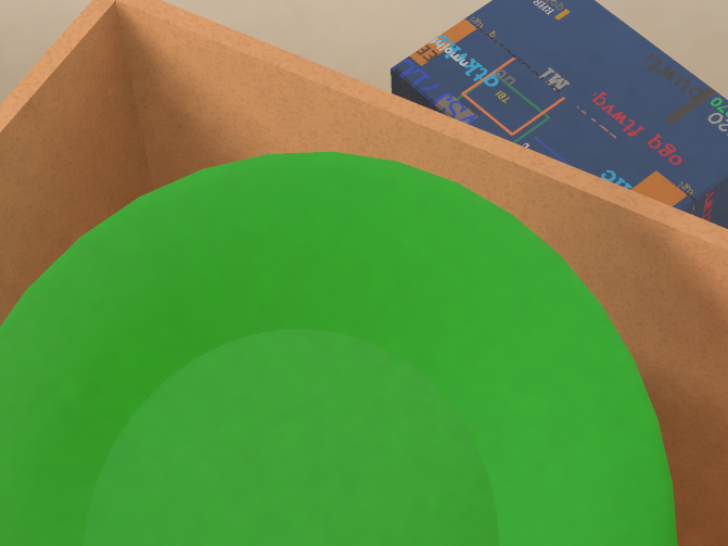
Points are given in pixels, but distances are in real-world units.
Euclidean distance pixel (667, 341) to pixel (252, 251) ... 13.8 cm
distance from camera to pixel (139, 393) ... 46.5 cm
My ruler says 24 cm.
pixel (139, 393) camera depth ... 24 cm
